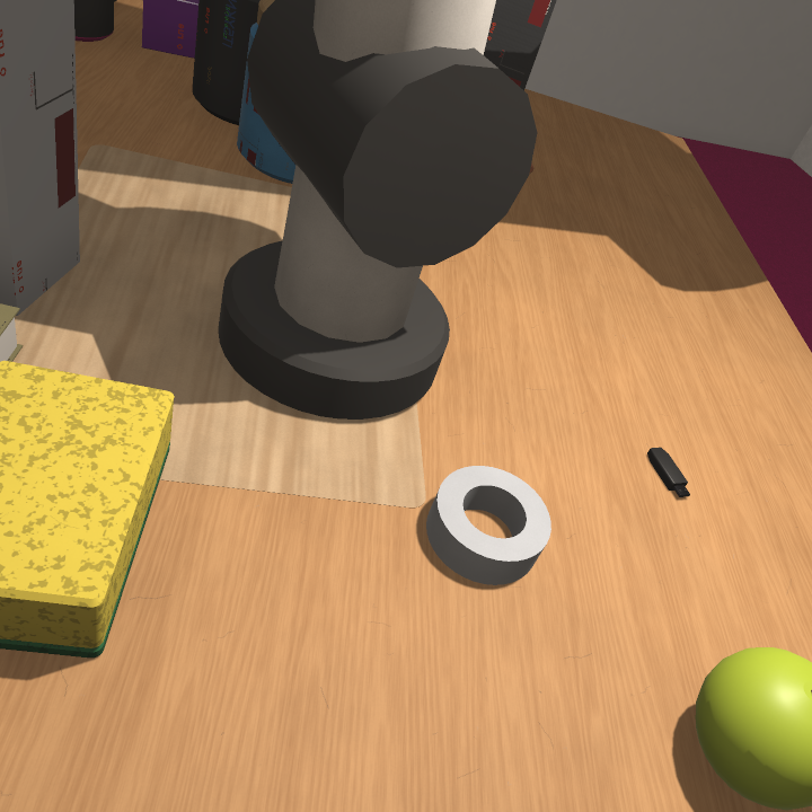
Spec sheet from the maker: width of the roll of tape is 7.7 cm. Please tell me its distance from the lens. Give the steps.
Actual span = 7.7 cm (as stated)
Endpoints: (434, 498), (541, 552)
Apparent span = √((541 - 434)² + (552 - 498)²) = 120 px
Focal length ≈ 760 px
Depth = focal length × actual span / apparent span = 760 × 7.7 / 120 = 48.8 cm
